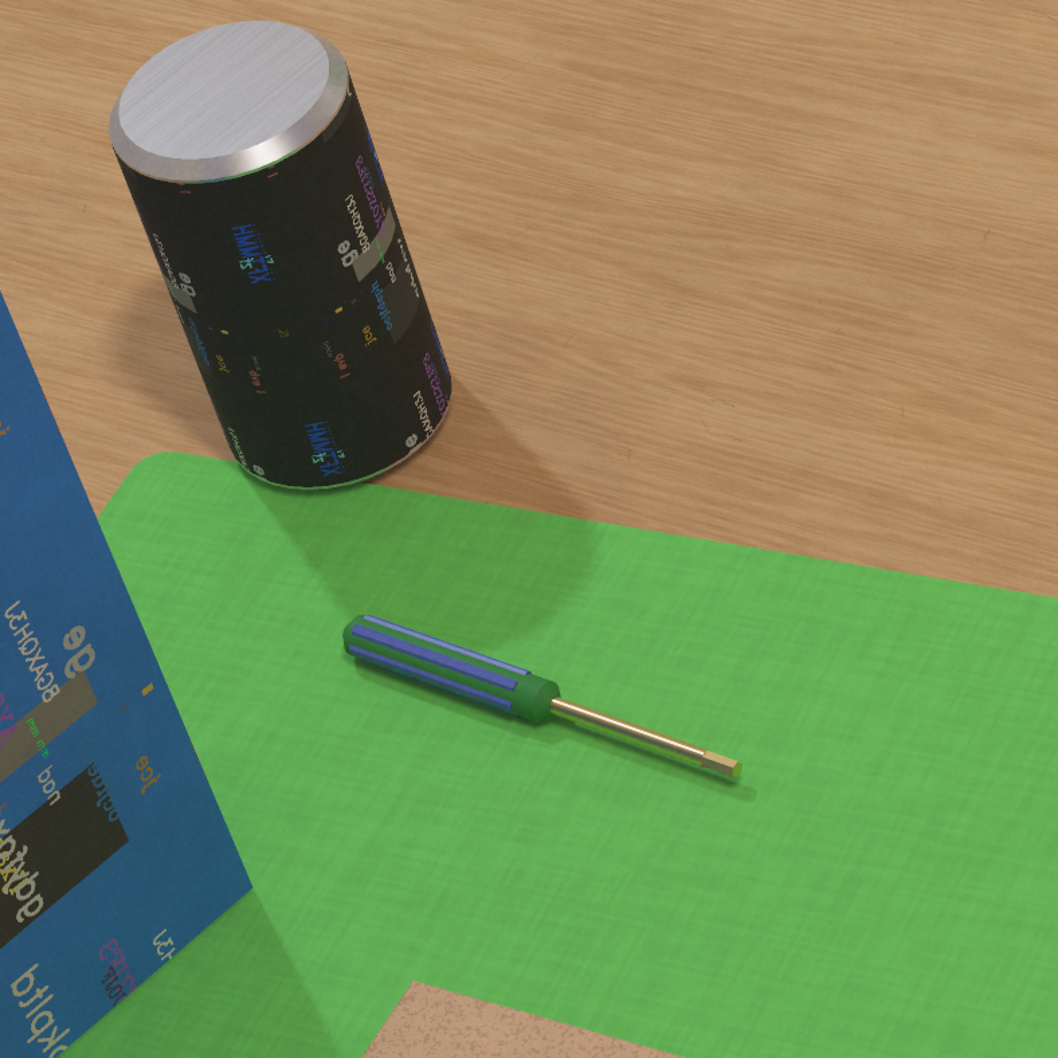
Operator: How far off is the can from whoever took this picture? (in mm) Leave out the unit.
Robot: 1201
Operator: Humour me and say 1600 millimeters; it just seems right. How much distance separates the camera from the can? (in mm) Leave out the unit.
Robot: 1201
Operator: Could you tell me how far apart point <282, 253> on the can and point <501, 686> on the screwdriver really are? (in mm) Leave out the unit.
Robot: 132
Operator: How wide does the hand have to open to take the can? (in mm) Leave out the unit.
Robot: 65
